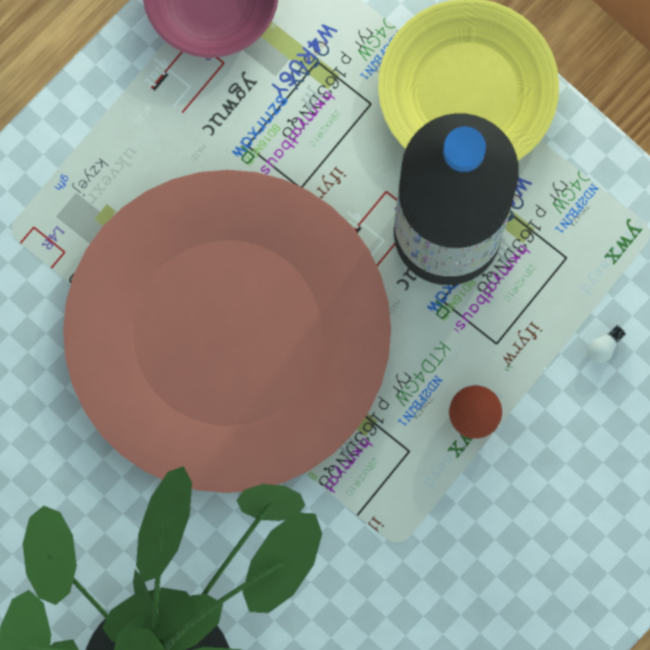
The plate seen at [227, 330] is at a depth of 2.73 metres.
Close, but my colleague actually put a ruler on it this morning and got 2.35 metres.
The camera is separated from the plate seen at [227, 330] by 2.35 metres.
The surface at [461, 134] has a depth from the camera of 2.1 metres.
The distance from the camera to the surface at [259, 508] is 2.14 metres.
